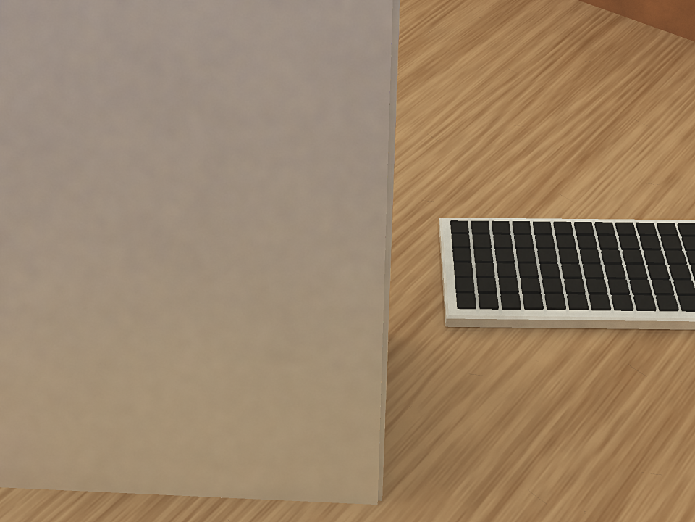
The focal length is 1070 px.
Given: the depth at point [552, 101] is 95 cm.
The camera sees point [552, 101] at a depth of 95 cm.
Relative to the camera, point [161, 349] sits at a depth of 55.7 cm.
